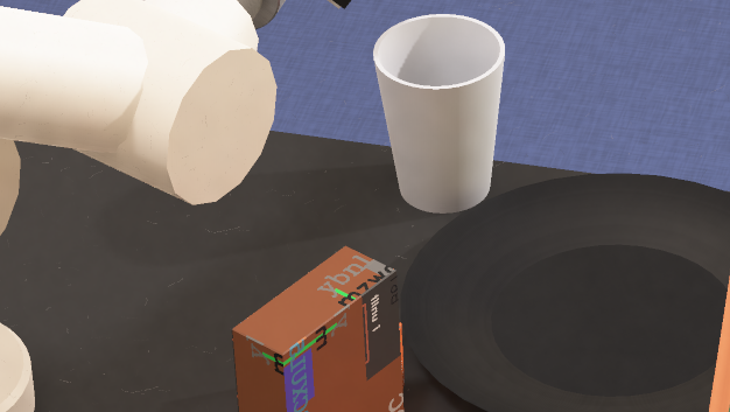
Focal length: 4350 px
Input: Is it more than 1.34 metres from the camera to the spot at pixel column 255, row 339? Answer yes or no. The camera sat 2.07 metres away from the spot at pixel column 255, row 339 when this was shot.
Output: yes
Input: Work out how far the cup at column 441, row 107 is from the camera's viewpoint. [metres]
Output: 2.36 metres
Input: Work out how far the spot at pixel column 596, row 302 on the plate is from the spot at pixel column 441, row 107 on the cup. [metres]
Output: 0.14 metres
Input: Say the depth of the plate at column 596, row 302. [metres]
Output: 2.33 metres
